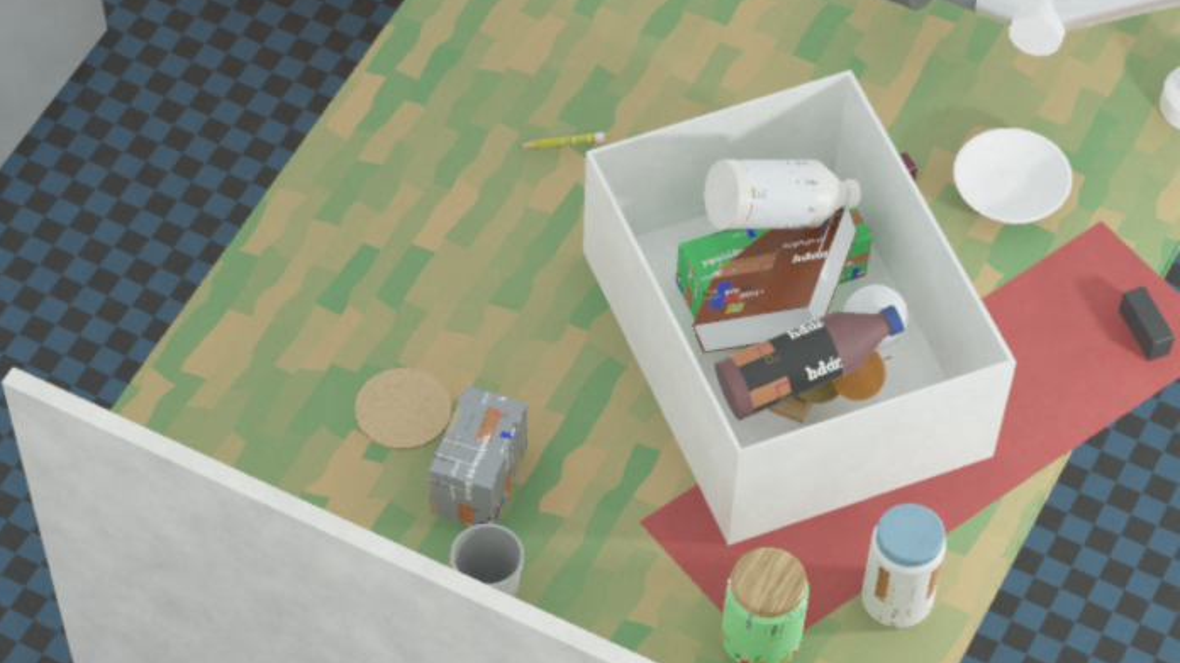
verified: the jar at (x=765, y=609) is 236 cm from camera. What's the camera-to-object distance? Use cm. 236
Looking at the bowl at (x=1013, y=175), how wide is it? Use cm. 10
